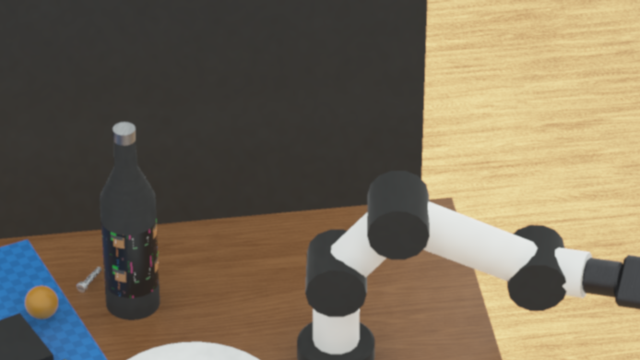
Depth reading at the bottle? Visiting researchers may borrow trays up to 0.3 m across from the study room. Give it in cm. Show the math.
Physical size ≈ 7.4 cm
Edges: (101, 222), (156, 219)
Apparent size = sqrt((156 - 101)^2 + (222 - 219)^2) = 55 px
Focal length ≈ 2850 px
Depth = focal length * physical size / apparent size = 2850 * 7.4 / 55 = 383.5 cm
